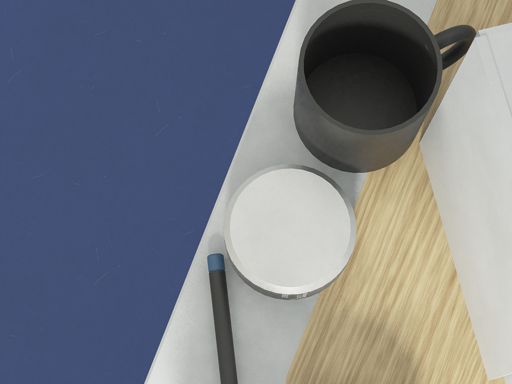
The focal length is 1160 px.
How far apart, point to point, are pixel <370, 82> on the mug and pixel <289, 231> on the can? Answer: 128 mm
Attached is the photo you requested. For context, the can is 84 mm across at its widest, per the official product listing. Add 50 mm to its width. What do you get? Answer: 134 mm
